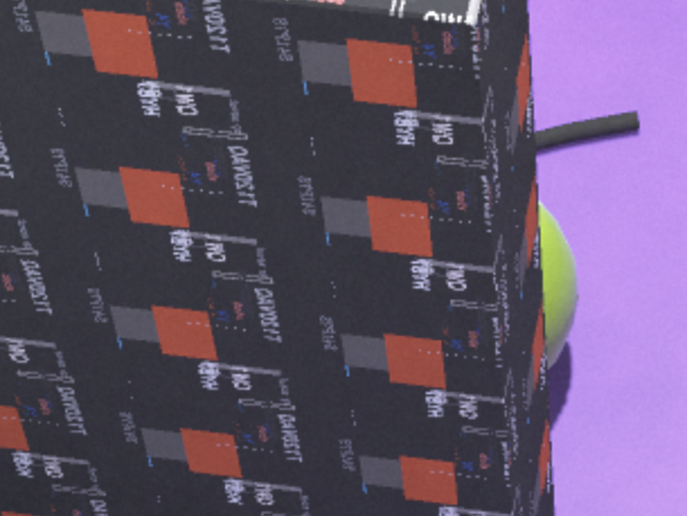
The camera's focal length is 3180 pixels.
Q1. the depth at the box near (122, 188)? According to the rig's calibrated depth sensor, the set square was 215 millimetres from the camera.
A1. 719 millimetres.

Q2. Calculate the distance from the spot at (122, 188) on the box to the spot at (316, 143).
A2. 53 millimetres.

